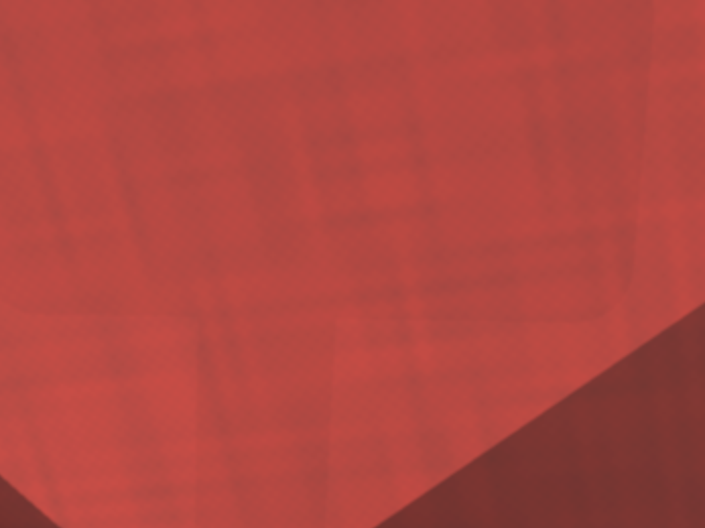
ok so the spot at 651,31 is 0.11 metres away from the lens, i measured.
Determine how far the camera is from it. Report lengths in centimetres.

11

